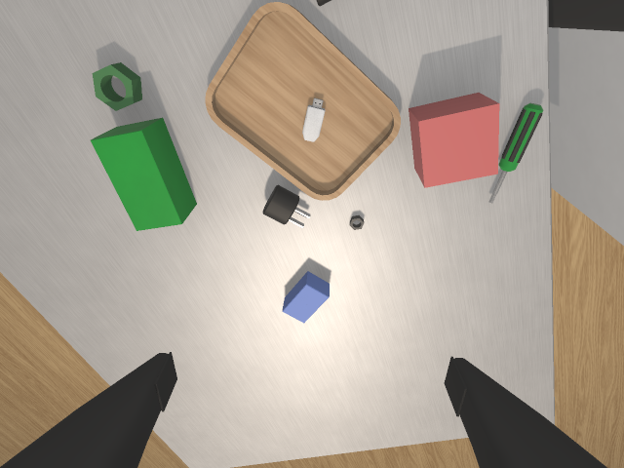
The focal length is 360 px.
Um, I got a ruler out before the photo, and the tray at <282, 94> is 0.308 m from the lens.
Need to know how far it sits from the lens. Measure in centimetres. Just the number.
30.8
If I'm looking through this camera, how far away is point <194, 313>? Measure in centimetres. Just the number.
45.3
